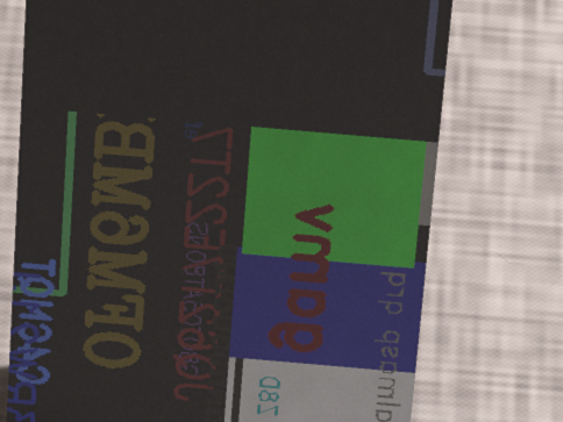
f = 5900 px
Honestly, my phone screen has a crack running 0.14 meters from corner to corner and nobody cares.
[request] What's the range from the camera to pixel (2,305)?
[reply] Around 1.42 meters.
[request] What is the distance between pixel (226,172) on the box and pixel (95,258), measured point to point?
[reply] Around 0.04 meters.
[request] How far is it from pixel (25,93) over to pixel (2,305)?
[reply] Around 0.15 meters.
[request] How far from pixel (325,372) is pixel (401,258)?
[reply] Around 0.04 meters.
